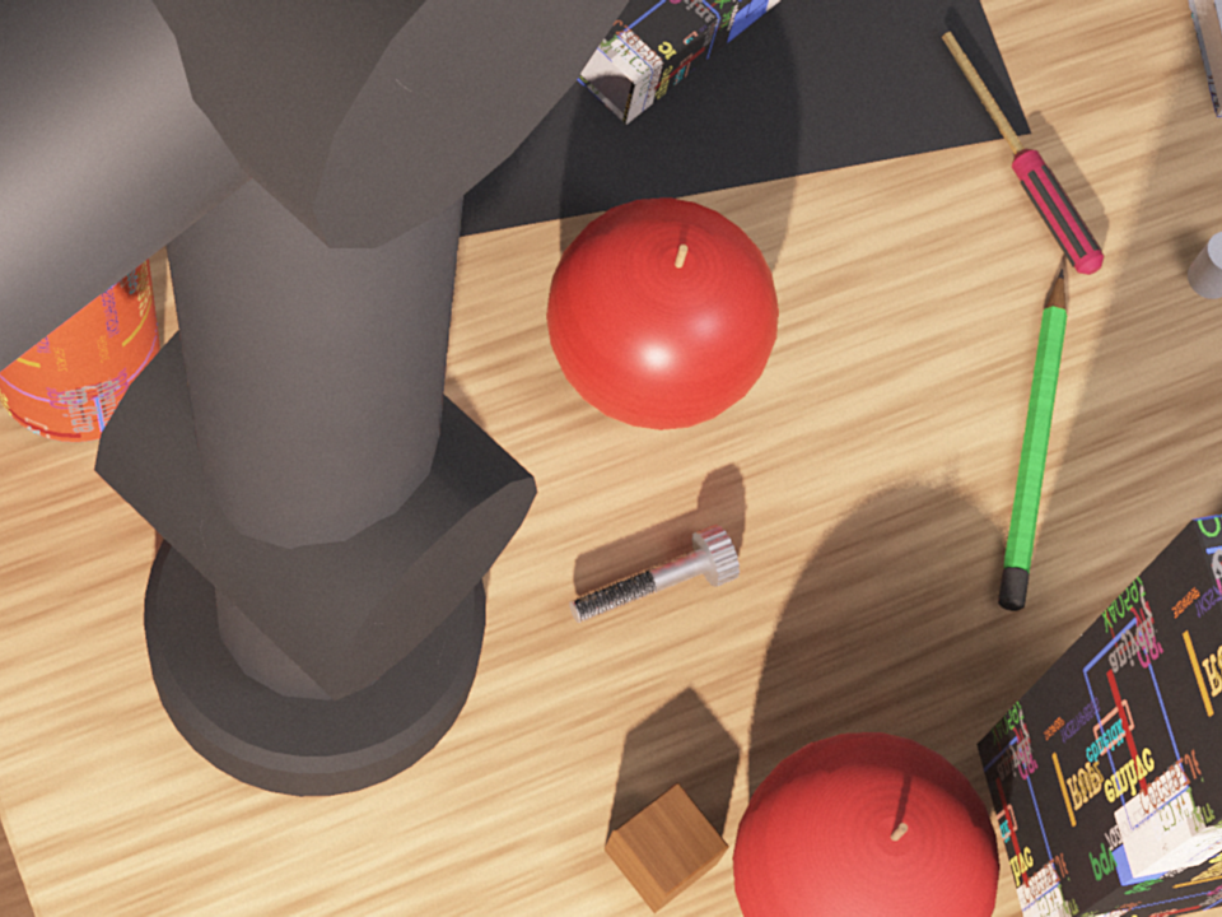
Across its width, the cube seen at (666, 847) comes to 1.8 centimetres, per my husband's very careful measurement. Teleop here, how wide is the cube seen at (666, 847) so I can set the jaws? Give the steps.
Actual size = 1.8 cm (as stated)
No estimate is needed, so the answer is 1.8 cm.
